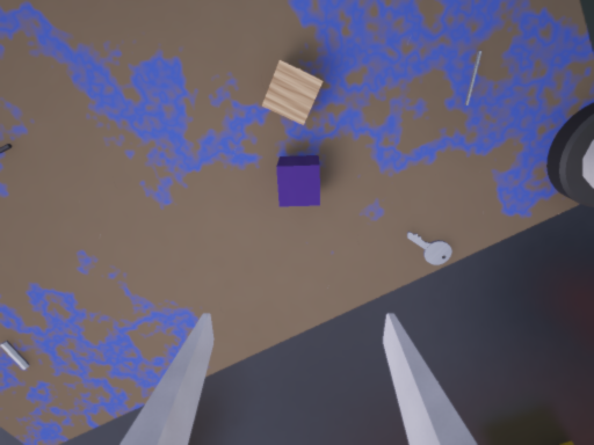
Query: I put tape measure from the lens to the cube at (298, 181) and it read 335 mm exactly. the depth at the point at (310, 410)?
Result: 1715 mm.
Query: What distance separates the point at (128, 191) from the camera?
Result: That's 388 mm.
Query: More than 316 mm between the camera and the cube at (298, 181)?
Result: yes
